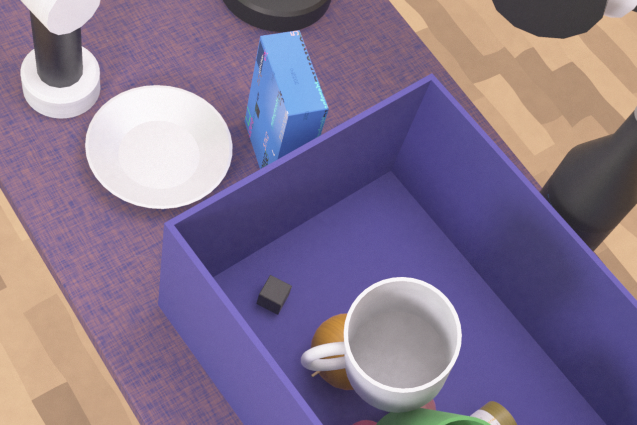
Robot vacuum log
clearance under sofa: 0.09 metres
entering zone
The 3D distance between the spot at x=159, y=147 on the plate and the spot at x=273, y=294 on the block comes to 0.21 metres.
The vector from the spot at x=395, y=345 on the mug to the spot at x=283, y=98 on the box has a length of 0.25 metres.
